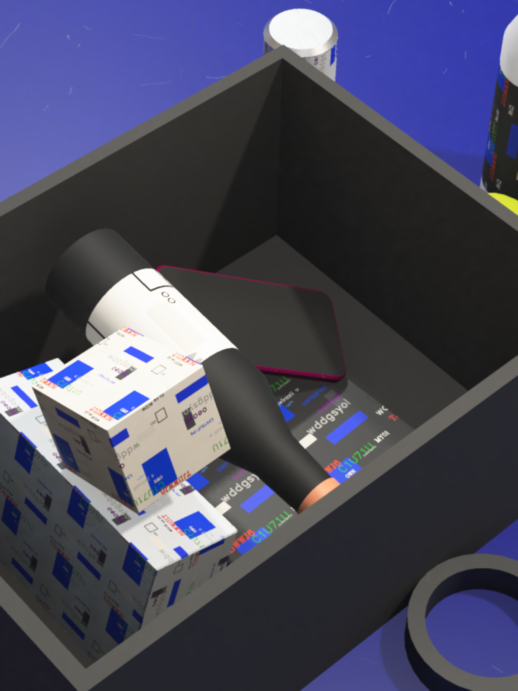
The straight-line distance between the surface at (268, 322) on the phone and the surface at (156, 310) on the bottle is 5 in.
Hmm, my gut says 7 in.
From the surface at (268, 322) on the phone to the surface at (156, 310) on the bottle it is 5 in.
